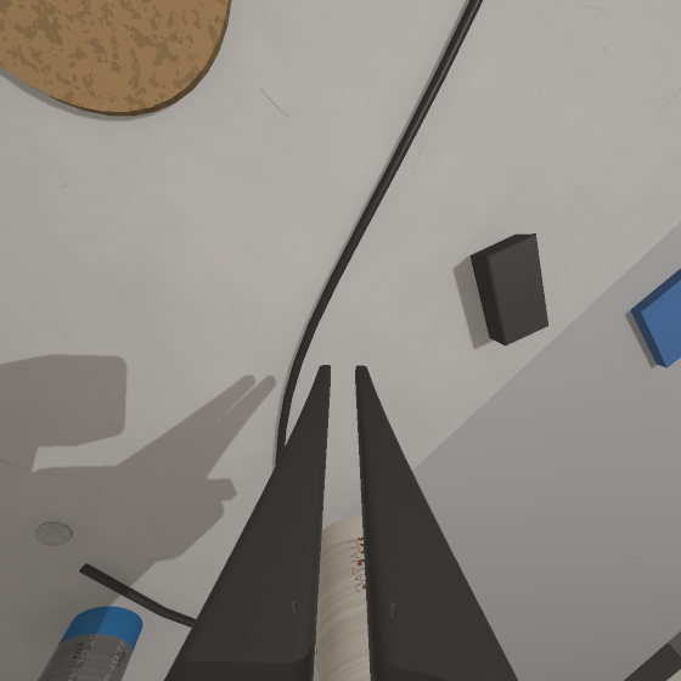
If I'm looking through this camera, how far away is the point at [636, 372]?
200 mm.
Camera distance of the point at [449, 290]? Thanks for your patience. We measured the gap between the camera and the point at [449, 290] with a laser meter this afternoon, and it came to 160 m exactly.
160 m can't be right. It looks like about 155 mm.
